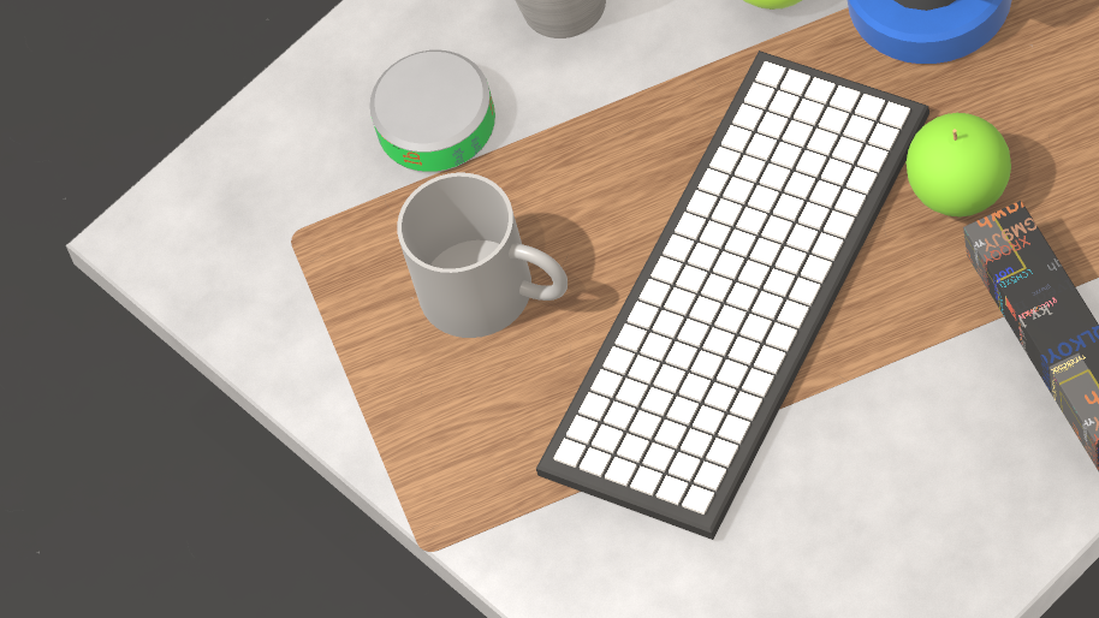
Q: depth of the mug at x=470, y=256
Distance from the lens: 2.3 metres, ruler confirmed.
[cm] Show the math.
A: Distance ≈ 230.0 cm (your figure)
So the depth is 230.0 cm.
